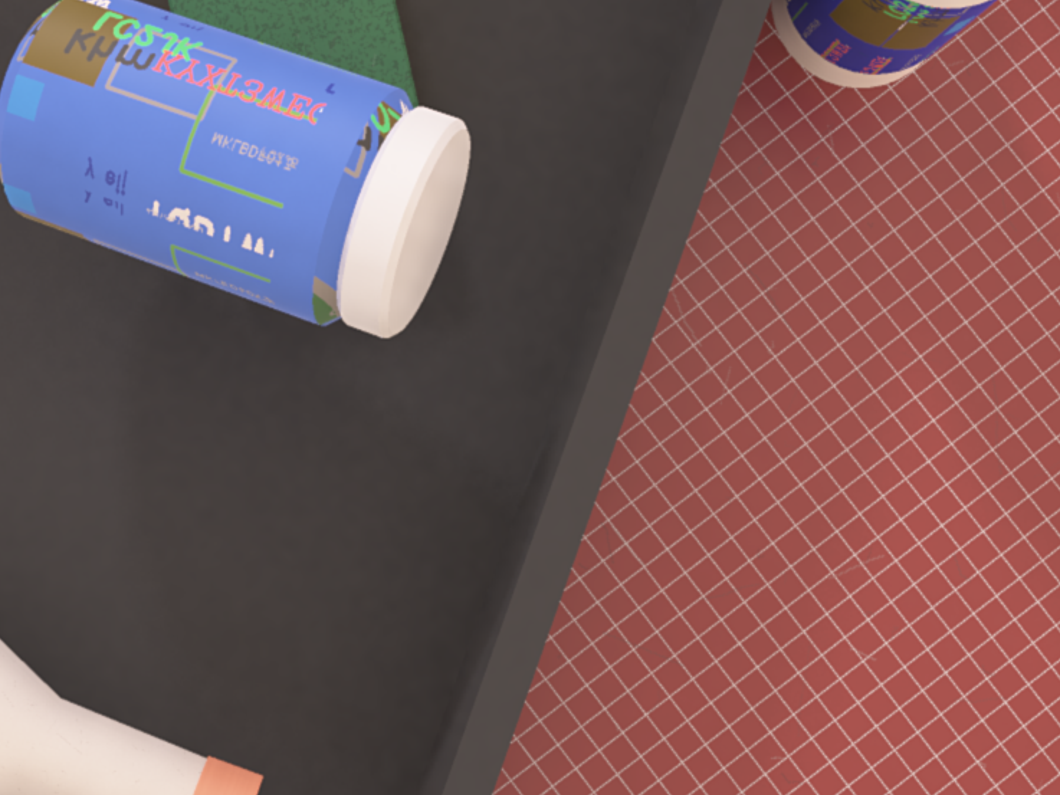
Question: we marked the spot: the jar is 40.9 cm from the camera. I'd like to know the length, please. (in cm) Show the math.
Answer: Distance ~ 40.9 cm (given)
Endpoints: (2, 87), (449, 236)
Size in the image = sqrt((449 - 2)**2 + (236 - 87)**2) = 471 px
Focal length ~ 1640 px
Physical size = distance * size in the image / focal length = 40.9 * 471 / 1640 = 11.7 cm
